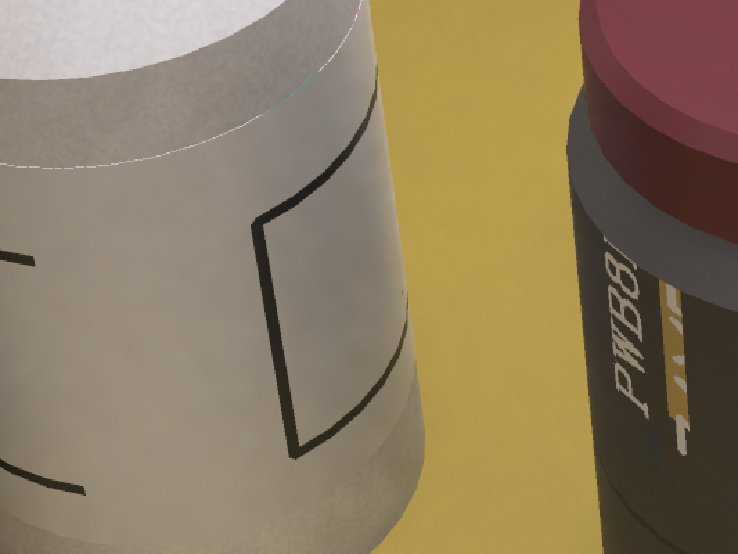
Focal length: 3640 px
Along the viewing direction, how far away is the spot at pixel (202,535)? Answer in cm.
44.7 cm.
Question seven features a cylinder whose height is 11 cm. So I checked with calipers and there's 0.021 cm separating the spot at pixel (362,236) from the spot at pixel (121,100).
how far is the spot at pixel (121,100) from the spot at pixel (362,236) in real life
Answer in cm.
About 4.6 cm, going by the photo. Is 0.021 cm a typo?
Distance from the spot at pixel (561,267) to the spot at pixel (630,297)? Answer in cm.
11 cm.
